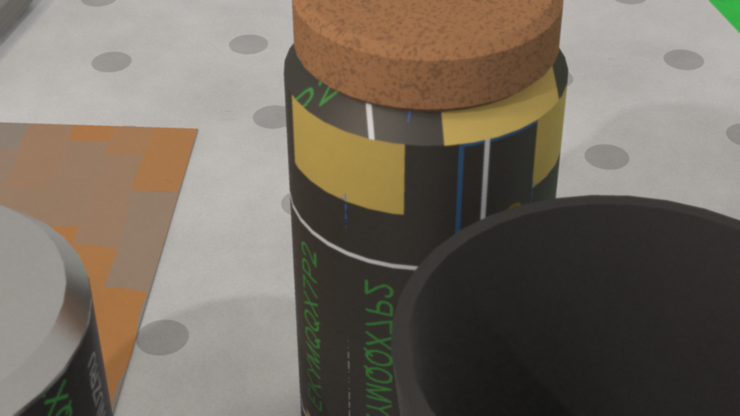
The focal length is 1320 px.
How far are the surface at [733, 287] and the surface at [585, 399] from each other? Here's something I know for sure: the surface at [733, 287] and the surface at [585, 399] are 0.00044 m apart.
About 0.043 m, going by the photo. Is 0.00044 m a typo?
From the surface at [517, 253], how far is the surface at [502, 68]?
approximately 0.036 m
